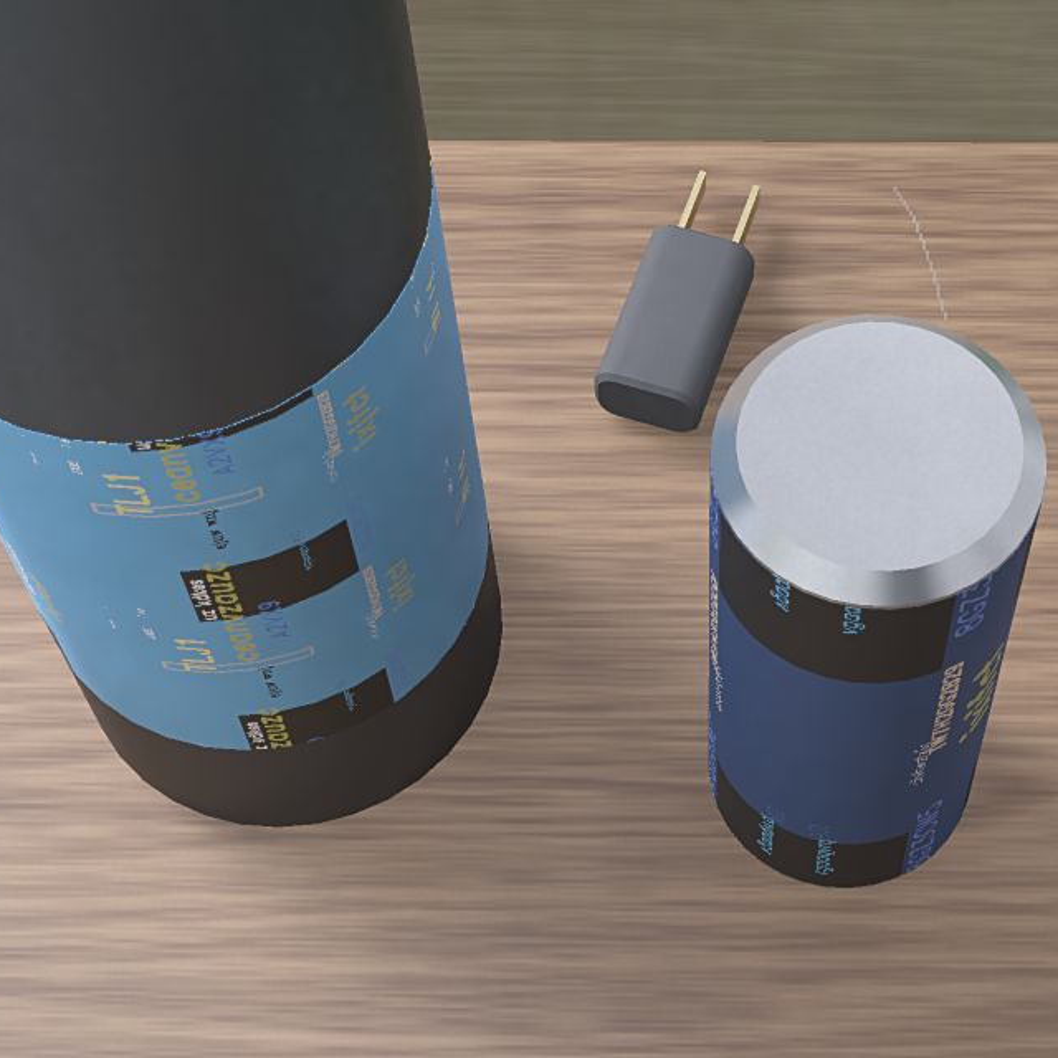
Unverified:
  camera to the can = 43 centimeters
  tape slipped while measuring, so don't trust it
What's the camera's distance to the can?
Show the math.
Real size ≈ 5.1 cm
Endpoints: (709, 600), (1015, 602)
Apparent size = √((1015 - 709)² + (602 - 600)²) = 306 px
Focal length ≈ 2520 px
Distance = focal length × real size / apparent size = 2520 × 5.1 / 306 = 42.0 cm
